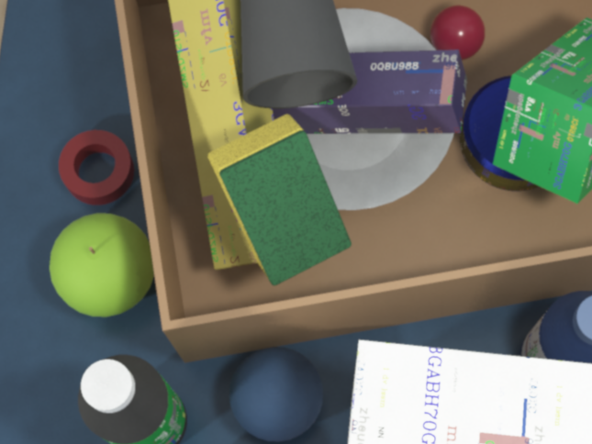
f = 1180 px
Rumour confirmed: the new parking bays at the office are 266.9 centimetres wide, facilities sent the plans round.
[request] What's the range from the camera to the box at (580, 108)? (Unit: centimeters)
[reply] Approx. 75.2 cm.
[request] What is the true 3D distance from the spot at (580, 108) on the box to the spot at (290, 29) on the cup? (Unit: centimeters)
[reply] Approx. 19.5 cm.
